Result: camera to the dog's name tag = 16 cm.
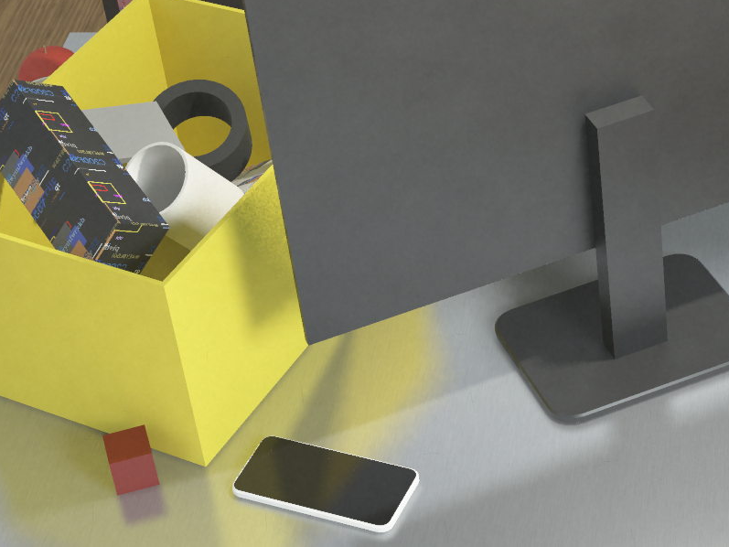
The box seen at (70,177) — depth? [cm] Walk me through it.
Physical size ≈ 22.1 cm
Endpoints: (3, 94), (139, 273)
Size in the image = √((139 − 3)² + (273 − 94)²) = 225 px
Focal length ≈ 2240 px
Depth = focal length × physical size / size in the image = 2240 × 22.1 / 225 = 220.0 cm
